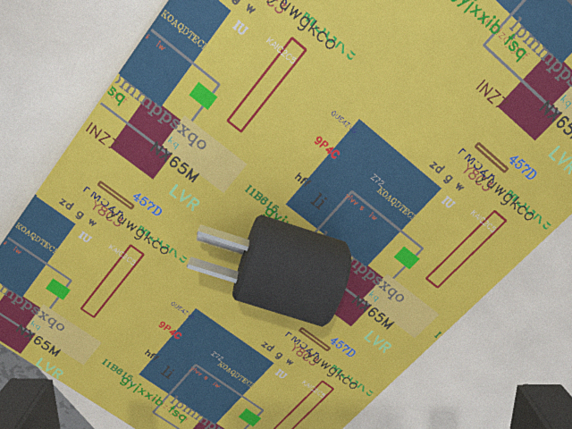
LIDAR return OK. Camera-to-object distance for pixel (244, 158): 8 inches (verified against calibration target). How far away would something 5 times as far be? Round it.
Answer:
40 inches.
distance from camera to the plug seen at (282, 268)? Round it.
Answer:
7 inches.
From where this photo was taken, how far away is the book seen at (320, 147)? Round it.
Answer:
8 inches.
